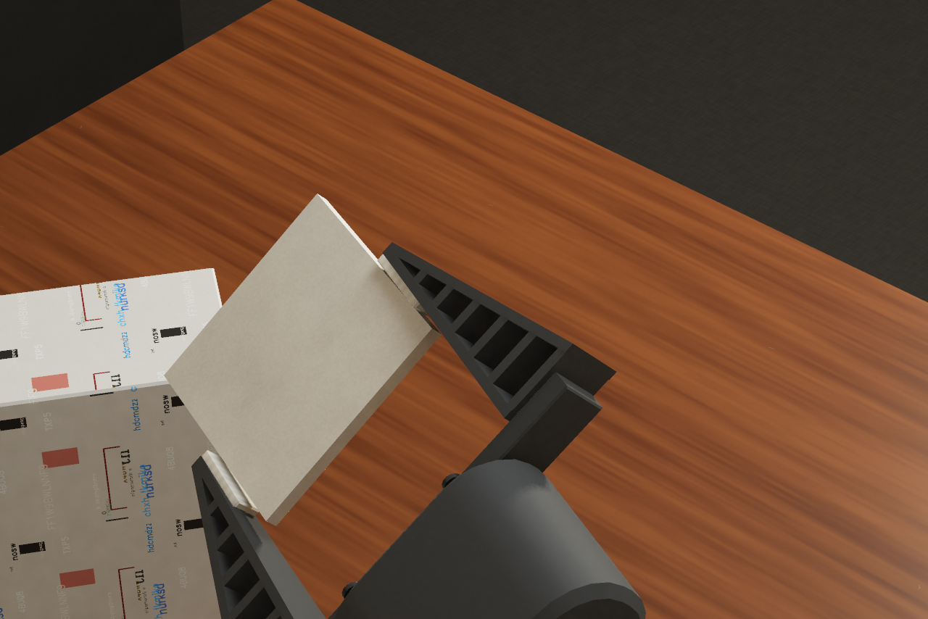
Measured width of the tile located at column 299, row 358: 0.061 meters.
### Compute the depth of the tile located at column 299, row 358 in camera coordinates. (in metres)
0.599 meters

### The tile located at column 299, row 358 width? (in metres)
0.061 meters

